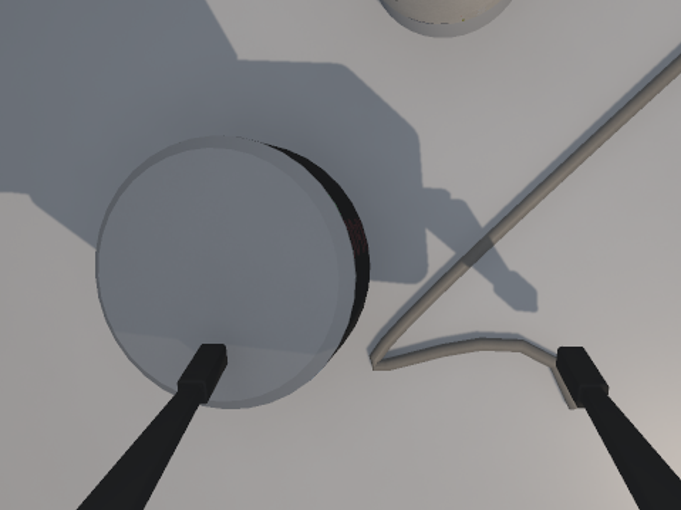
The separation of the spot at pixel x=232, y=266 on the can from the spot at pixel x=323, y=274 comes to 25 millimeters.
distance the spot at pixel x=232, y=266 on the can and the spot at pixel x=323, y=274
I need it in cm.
2.5 centimeters

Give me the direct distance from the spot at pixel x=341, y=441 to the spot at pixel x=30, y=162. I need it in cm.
14.1 centimeters

